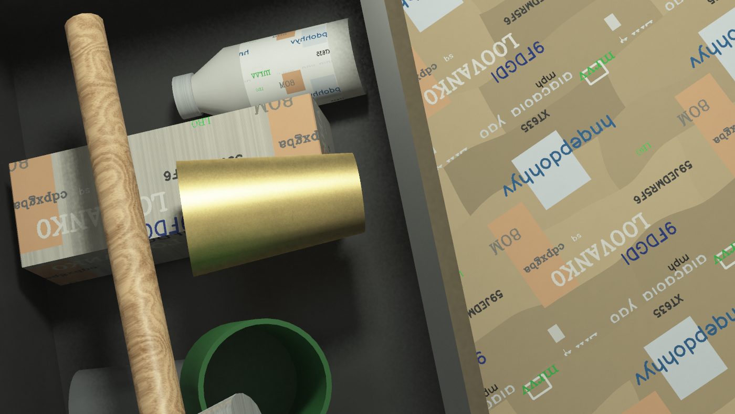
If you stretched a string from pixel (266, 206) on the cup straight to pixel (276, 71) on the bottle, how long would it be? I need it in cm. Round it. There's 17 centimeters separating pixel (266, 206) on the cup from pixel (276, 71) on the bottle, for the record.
17 centimeters

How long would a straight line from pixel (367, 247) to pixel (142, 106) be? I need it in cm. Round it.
approximately 24 centimeters

